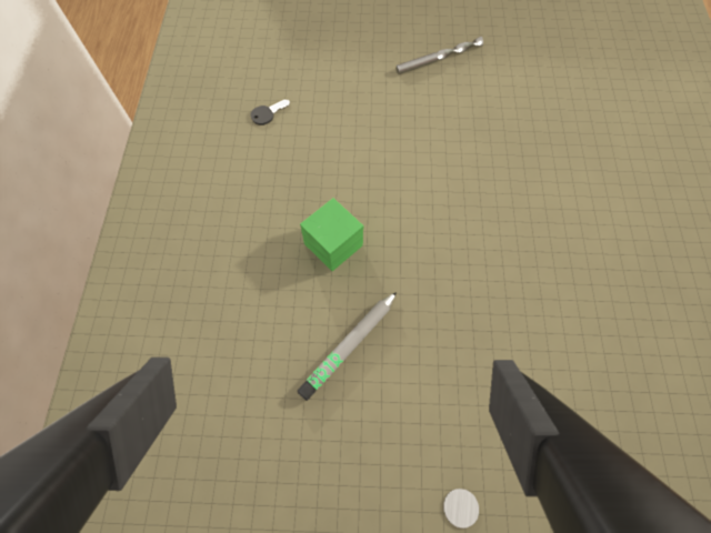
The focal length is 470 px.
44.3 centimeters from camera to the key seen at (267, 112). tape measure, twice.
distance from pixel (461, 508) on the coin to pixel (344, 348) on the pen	13.1 centimeters
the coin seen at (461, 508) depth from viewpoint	30.9 centimeters
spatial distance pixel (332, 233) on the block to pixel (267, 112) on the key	16.4 centimeters
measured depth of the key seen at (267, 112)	44.3 centimeters
